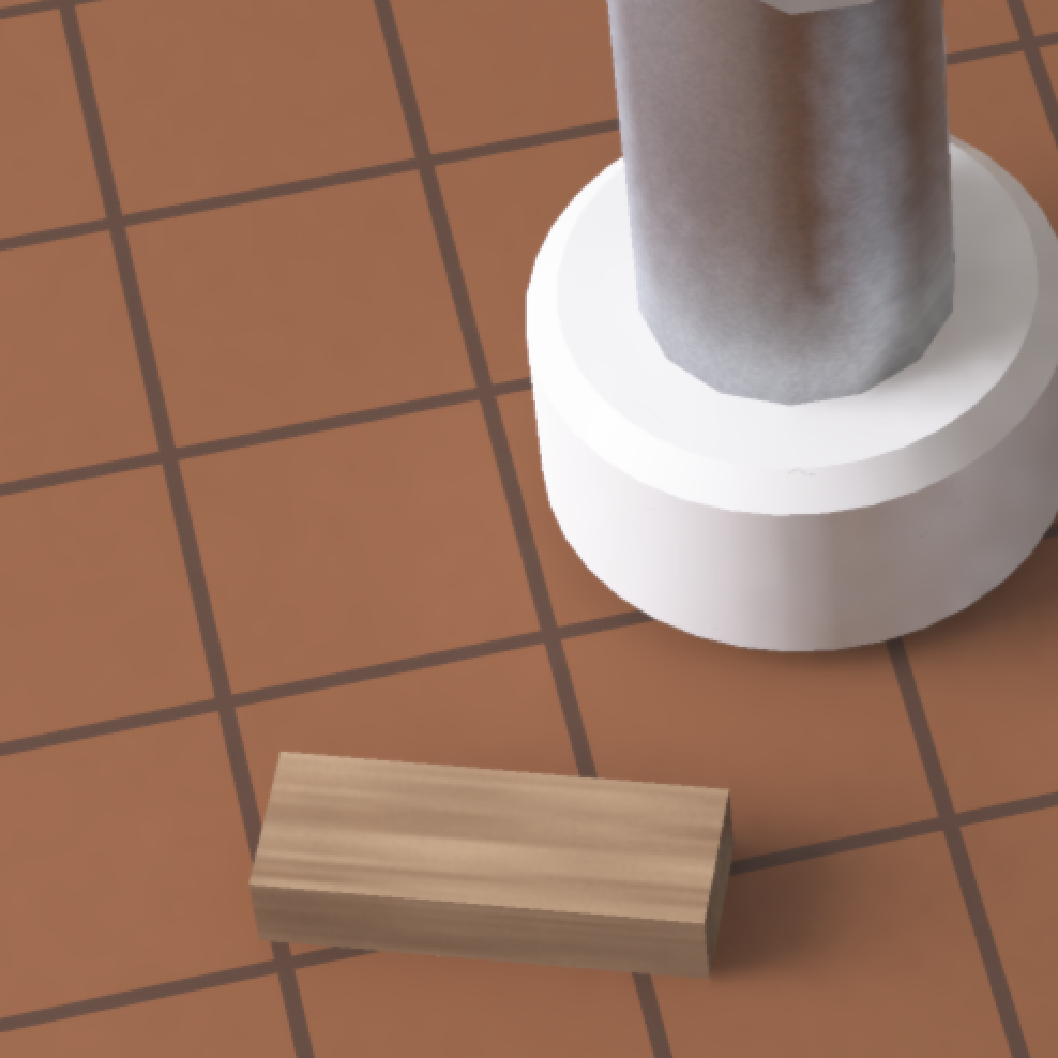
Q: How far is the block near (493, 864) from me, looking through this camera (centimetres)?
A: ~82.4cm
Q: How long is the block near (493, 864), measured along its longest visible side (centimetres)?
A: ~5.7cm
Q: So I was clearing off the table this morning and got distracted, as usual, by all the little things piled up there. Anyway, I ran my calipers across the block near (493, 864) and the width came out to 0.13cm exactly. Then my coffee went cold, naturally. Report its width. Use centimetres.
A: It looks closer to 2.3cm, so I'd double-check that 0.13cm.
